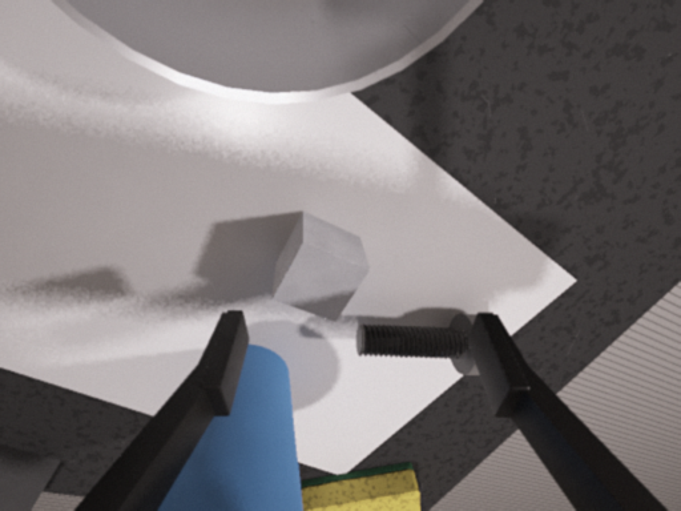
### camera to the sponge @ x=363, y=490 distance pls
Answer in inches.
11.9 in

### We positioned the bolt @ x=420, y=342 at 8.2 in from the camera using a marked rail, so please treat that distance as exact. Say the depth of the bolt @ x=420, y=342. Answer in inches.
8.2 in

